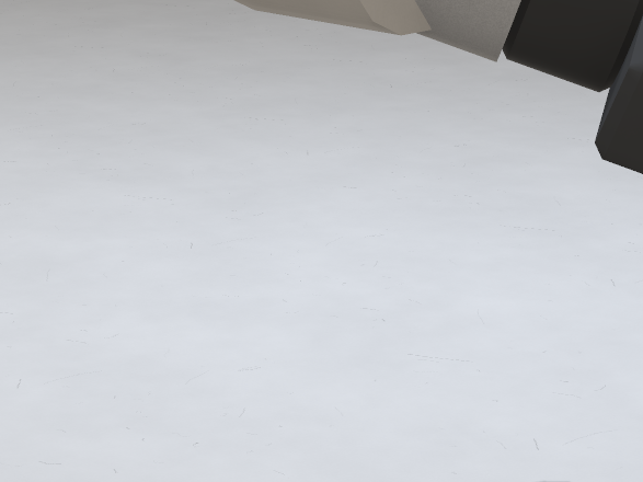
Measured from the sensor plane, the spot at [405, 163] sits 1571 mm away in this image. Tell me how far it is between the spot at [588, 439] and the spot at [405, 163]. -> approx. 594 mm
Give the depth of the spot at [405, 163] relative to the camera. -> 1571 mm
